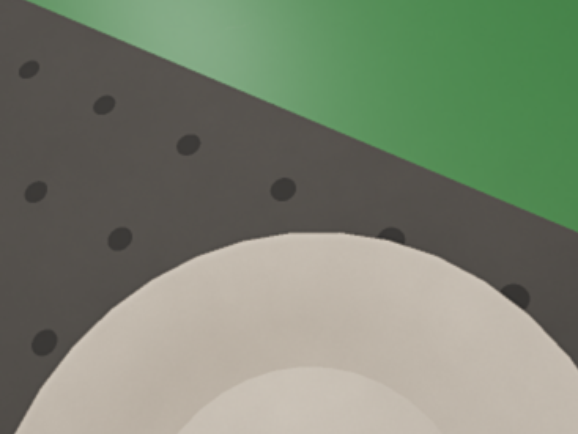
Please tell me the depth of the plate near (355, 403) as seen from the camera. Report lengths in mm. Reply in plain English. Estimated at 194 millimetres.
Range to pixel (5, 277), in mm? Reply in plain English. Somewhere near 249 millimetres.
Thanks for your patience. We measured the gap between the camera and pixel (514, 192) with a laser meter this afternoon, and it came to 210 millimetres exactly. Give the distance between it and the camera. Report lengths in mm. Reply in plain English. 210 millimetres, as you mentioned.
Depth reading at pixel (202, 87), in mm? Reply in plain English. Depth: 259 millimetres.
